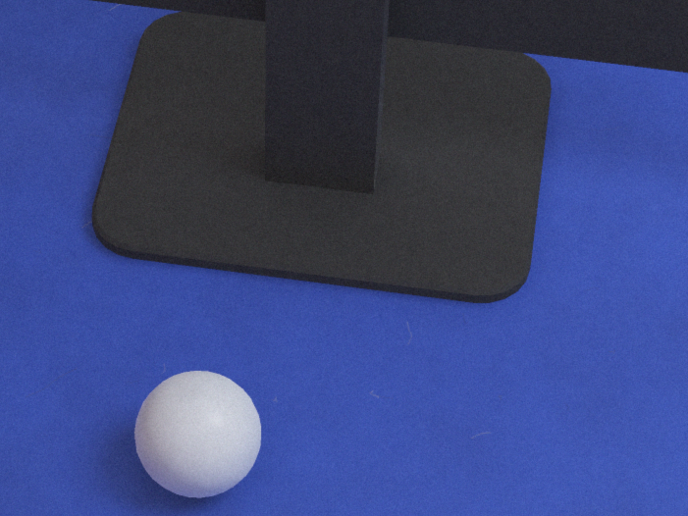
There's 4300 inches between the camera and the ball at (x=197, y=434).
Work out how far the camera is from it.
About 37.9 inches, going by the photo. Is 4300 inches a typo?
